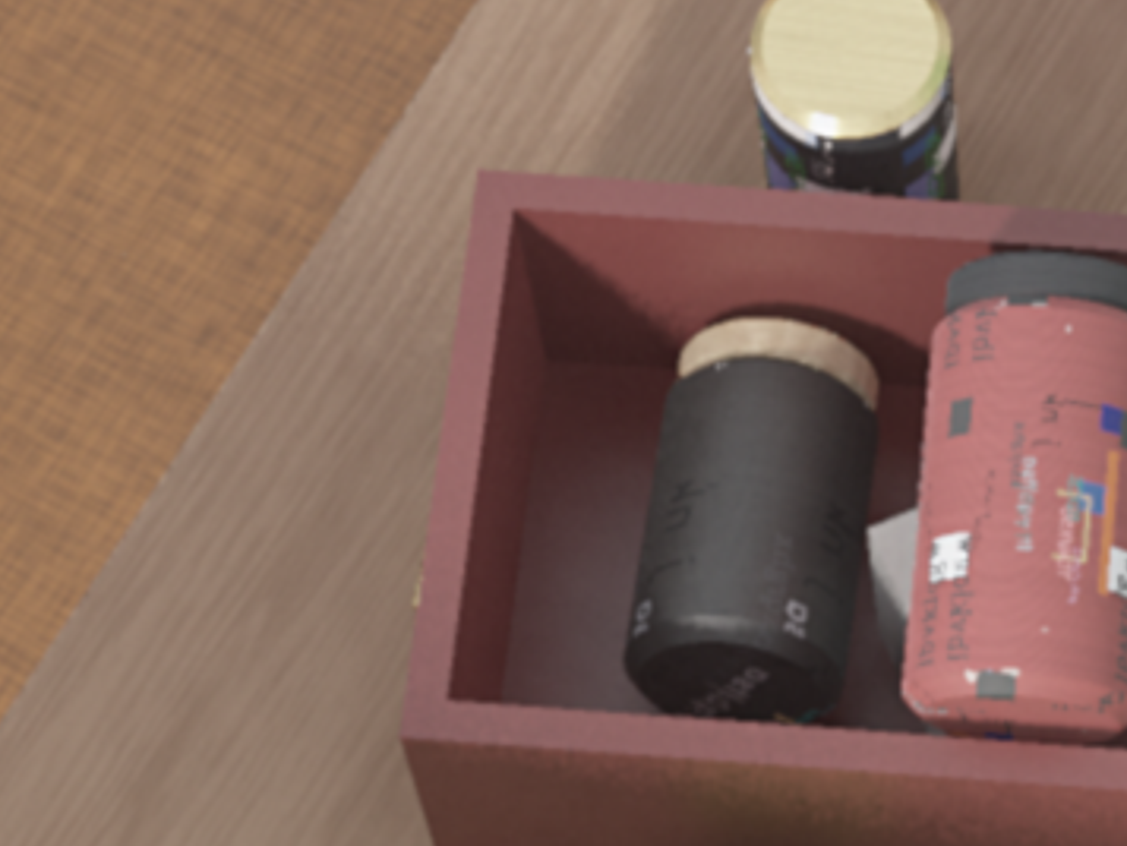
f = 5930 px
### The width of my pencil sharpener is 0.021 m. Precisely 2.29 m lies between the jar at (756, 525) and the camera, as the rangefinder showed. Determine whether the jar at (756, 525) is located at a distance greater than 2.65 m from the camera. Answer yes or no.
No

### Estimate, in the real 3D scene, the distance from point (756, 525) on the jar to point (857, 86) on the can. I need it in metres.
0.18 m

